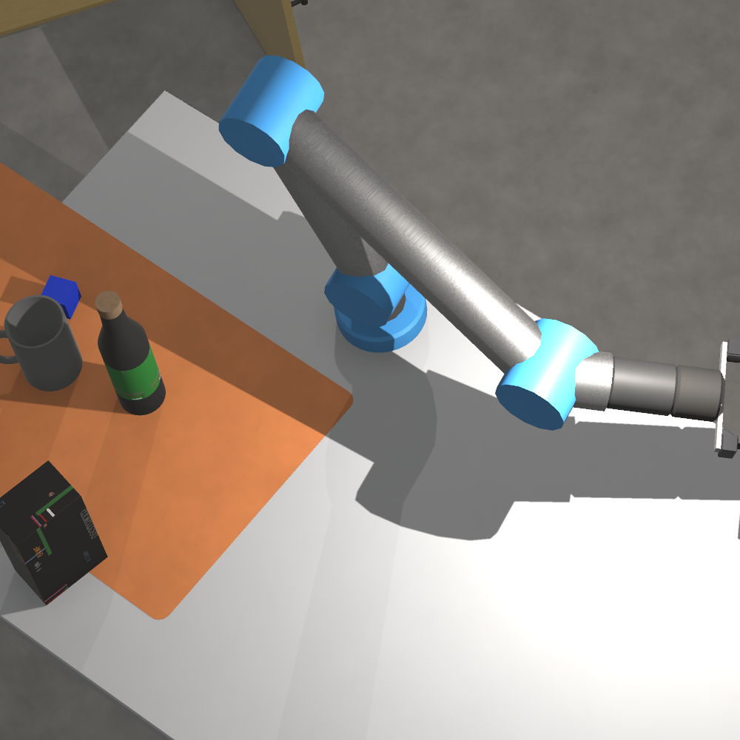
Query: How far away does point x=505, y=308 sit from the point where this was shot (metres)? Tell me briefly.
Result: Close to 3.35 metres.
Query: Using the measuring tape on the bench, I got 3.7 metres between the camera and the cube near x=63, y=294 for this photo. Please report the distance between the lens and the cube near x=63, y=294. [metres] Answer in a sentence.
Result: The depth is 3.7 metres.
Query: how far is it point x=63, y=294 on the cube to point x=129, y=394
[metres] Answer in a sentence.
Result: I get 0.19 metres.
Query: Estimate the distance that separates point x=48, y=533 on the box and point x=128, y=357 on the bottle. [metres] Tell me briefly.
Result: Straight line: 0.25 metres.
